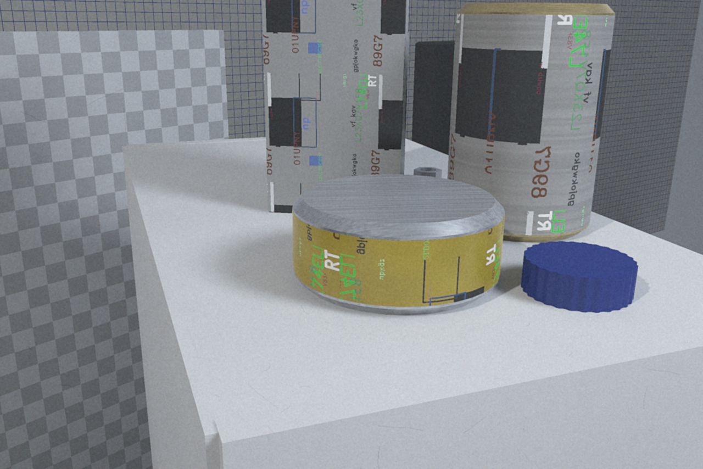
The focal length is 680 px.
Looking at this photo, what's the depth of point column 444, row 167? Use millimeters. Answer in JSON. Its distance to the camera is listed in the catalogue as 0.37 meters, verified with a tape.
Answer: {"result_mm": 370}
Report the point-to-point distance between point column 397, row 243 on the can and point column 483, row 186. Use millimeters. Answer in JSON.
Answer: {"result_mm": 80}
